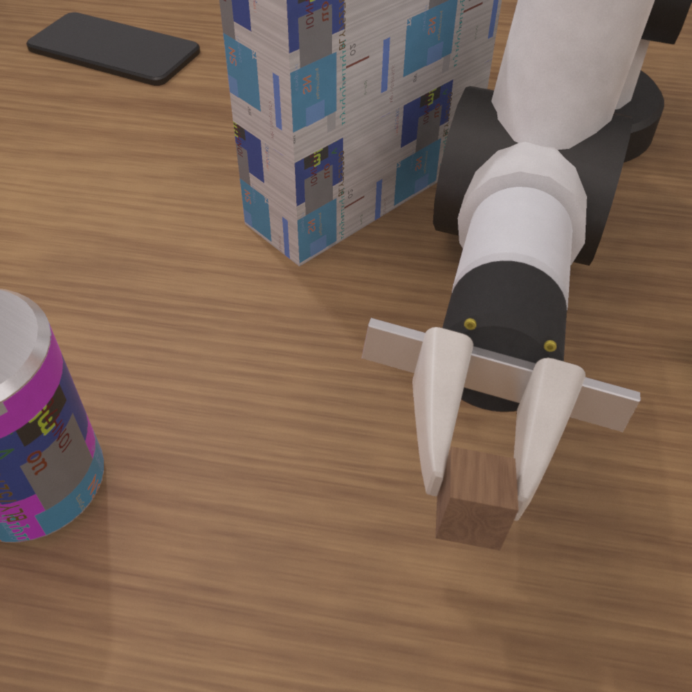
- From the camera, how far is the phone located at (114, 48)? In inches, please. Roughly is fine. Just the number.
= 27
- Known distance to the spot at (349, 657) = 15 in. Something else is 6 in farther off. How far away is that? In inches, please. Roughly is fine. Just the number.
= 21
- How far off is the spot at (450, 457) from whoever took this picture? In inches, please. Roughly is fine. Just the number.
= 12
